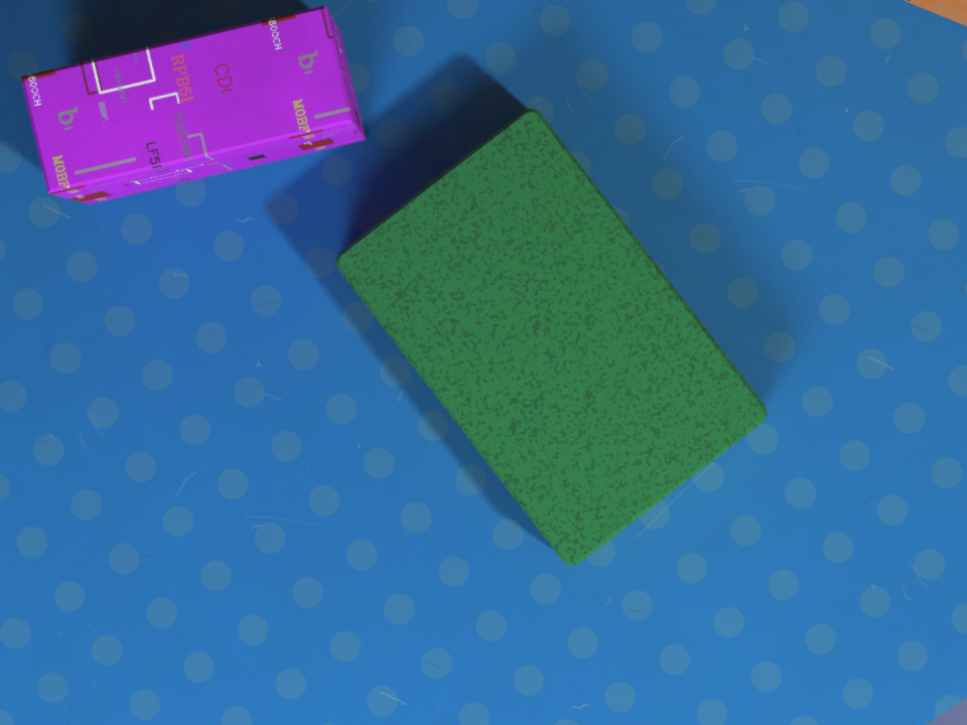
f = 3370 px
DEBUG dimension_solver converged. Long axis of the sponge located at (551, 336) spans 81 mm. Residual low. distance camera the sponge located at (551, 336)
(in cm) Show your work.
Physical size = 8.1 cm (given)
Opposite edges: (431, 181), (670, 491)
Size in the image = √((670 − 431)² + (491 − 181)²) = 391 px
Depth = focal length × physical size ÷ size in the image = 3370 × 8.1 ÷ 391 = 69.8 cm
